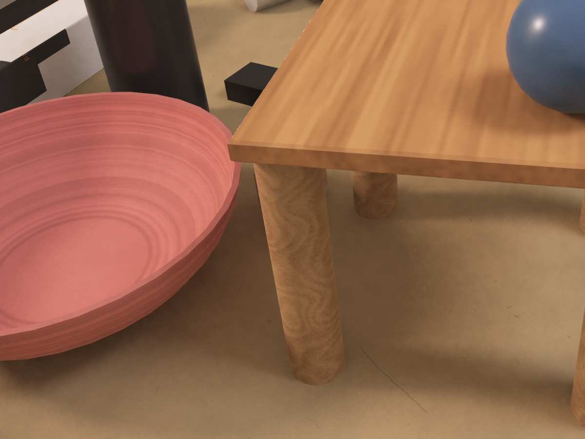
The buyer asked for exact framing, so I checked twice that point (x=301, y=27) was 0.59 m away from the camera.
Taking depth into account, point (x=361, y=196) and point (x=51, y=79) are 0.261 m apart.
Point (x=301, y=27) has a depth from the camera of 0.59 m.
